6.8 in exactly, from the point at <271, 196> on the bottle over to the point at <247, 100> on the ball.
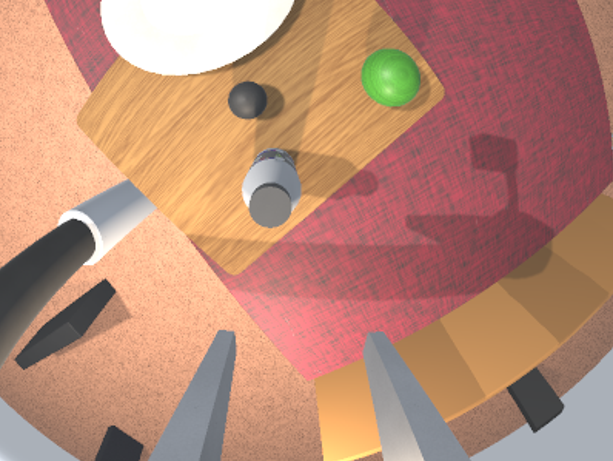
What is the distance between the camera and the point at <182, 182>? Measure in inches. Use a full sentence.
The distance from the camera to the point at <182, 182> is 16.9 in.

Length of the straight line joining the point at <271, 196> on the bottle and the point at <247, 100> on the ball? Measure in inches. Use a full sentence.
In the real scene, the point at <271, 196> on the bottle and the point at <247, 100> on the ball are separated by 6.8 in, point to point.

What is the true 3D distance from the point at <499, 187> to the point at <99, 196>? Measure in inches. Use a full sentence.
In the real scene, the point at <499, 187> and the point at <99, 196> are separated by 32.1 in, point to point.

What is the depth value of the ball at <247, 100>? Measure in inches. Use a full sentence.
Relative to the camera, the ball at <247, 100> sits at a depth of 13.5 in.

